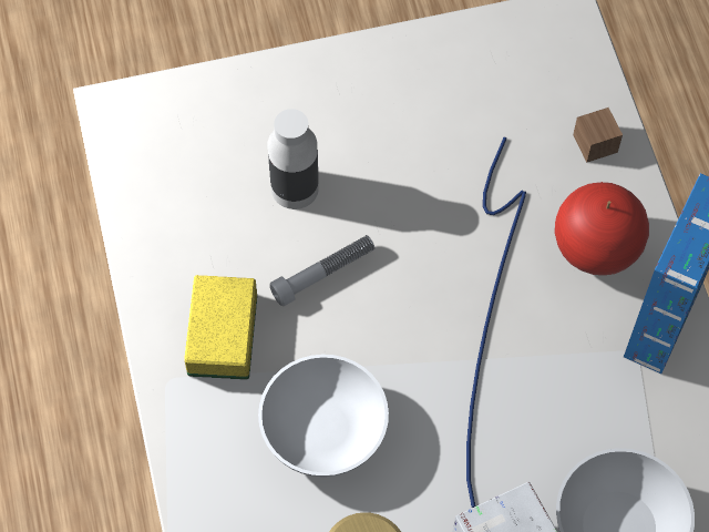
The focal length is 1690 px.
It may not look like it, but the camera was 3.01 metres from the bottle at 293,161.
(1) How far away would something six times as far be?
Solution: 18.06 metres
